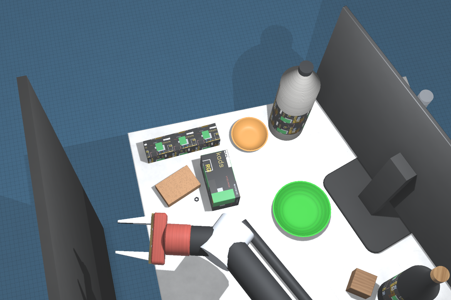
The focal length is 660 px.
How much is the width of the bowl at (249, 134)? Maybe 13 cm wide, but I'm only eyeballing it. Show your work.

Depth ≈ 163.7 cm
Edges: (231, 134), (267, 134)
Apparent span = 267 − 231 = 36 px
Actual span = depth × apparent span ÷ focal length = 163.7 × 36 ÷ 660 = 8.9 cm
